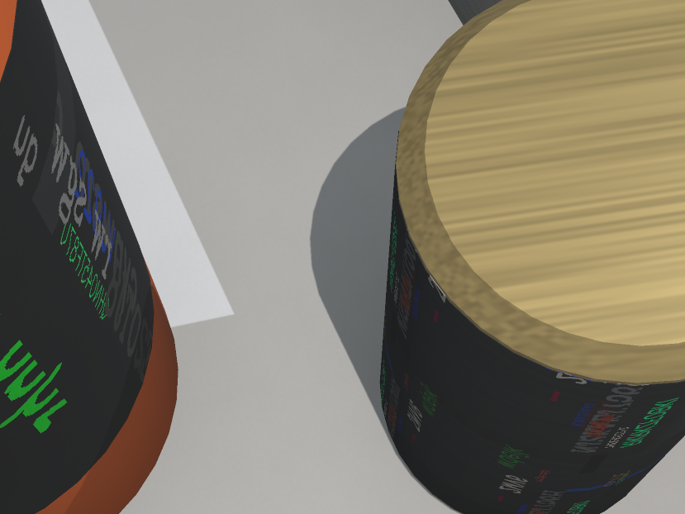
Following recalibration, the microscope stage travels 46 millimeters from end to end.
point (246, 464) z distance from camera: 288 millimeters
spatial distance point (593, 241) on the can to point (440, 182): 23 millimeters
